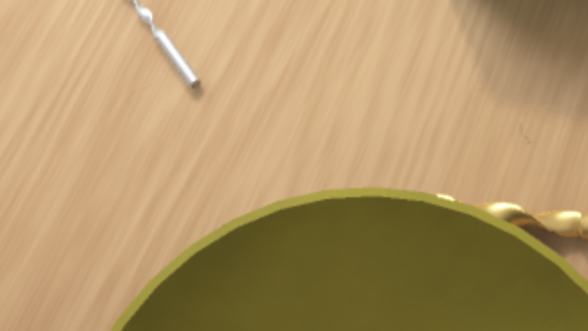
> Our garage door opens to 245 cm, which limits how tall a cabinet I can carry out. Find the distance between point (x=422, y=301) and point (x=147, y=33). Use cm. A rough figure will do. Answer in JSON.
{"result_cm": 16}
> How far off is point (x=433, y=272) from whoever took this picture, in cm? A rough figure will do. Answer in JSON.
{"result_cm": 28}
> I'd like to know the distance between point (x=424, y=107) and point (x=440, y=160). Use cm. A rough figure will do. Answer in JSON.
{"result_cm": 2}
